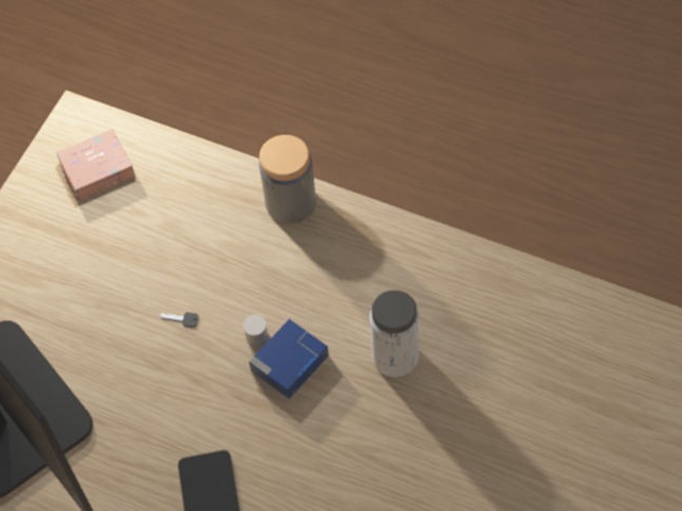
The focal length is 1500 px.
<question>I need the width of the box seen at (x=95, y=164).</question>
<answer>0.09 metres</answer>
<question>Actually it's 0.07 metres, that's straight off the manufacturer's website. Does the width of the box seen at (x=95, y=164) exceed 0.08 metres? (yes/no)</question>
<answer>no</answer>
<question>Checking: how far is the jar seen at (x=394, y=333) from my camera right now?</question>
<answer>1.49 metres</answer>
